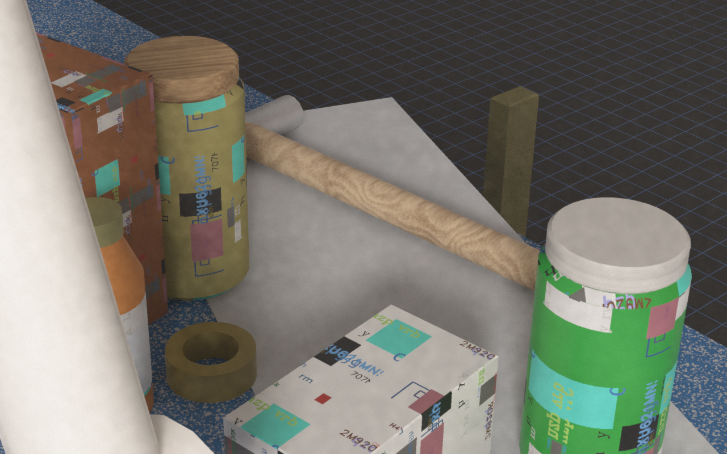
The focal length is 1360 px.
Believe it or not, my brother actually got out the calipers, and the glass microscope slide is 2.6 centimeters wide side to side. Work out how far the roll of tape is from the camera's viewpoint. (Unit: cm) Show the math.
True size ~ 5.1 cm
Edge pixels: (165, 362), (256, 362)
Apparent size = 256 - 165 = 91 px
Depth = focal length * true size / apparent size = 1360 * 5.1 / 91 = 76.2 cm
